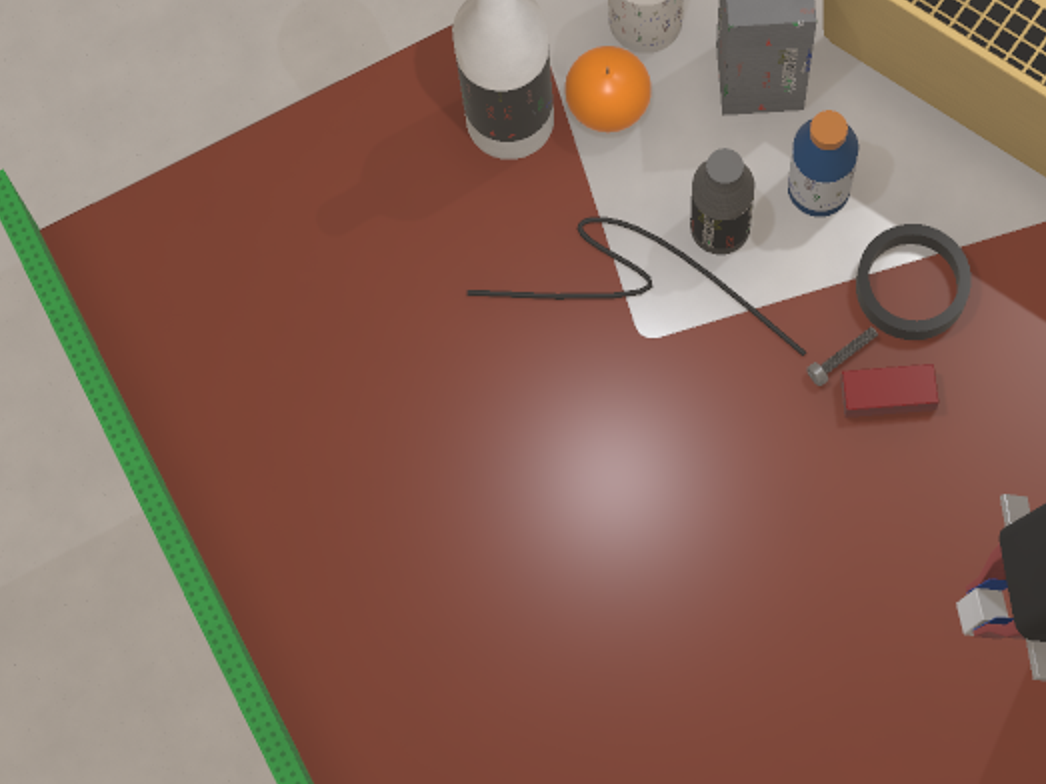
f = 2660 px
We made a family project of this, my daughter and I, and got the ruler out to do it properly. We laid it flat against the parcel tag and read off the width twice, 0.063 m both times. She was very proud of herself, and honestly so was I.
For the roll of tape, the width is 0.1 m.
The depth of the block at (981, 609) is 1.83 m.
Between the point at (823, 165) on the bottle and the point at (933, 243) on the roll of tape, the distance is 0.14 m.
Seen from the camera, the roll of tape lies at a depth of 2.24 m.
